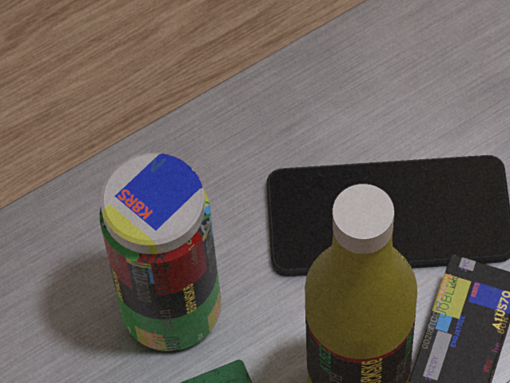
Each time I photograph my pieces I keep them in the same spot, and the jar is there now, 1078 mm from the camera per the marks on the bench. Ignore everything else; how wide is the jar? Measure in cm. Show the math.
Distance from the camera ≈ 107.8 cm (your figure)
Edge pixels: (108, 258), (214, 245)
Apparent size = √((214 − 108)² + (258 − 245)²) = 107 px
Focal length ≈ 1950 px
True size = distance from the camera × apparent size ÷ focal length = 107.8 × 107 ÷ 1950 = 5.9 cm
